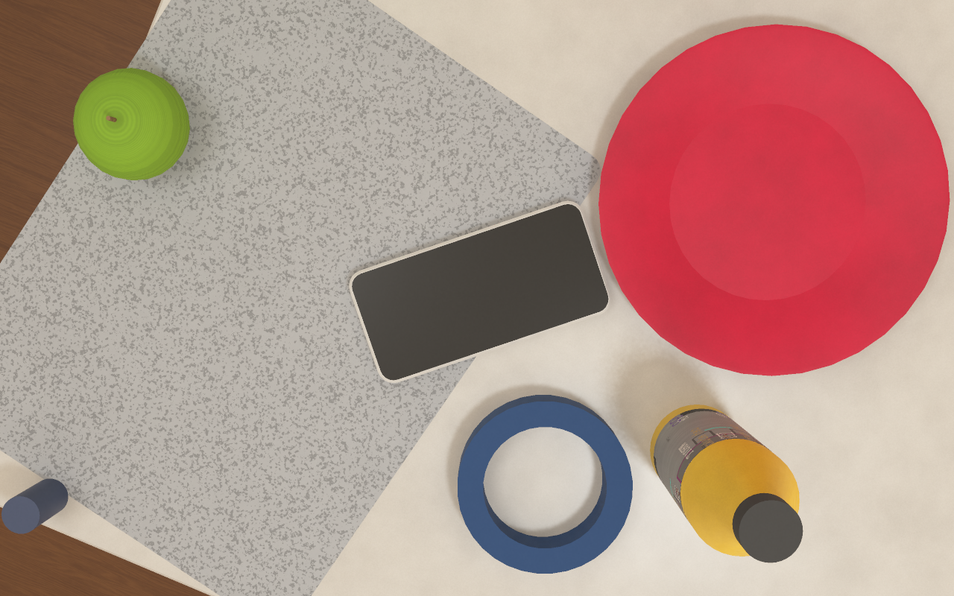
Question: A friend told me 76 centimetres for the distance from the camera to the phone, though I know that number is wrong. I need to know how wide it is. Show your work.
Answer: Depth ≈ 65.1 cm
Opposite edges: (461, 236), (499, 348)
Span in the image = sqrt((499 - 461)^2 + (348 - 236)^2) = 118 px
Focal length ≈ 1050 px
True span = depth * span in the image / focal length = 65.1 * 118 / 1050 = 7.3 cm
